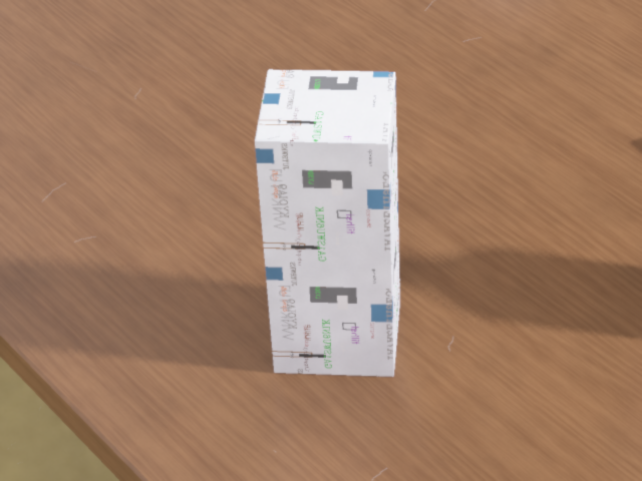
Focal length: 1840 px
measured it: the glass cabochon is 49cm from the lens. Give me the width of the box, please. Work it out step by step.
Depth ≈ 110.7 cm
Edge pixels: (261, 224), (398, 222)
Apparent span = √((398 − 261)² + (224 − 222)²) = 137 px
Physical span = depth × apparent span ÷ focal length = 110.7 × 137 ÷ 1840 = 8.2 cm
